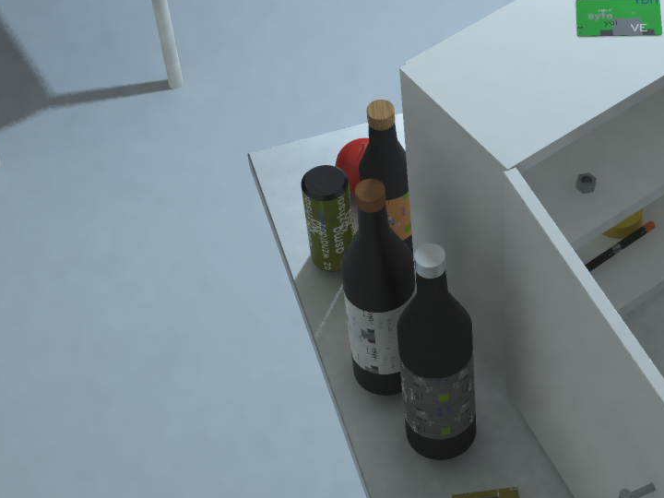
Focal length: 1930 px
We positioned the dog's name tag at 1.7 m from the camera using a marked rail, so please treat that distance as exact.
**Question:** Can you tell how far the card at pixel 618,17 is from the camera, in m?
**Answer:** about 1.95 m

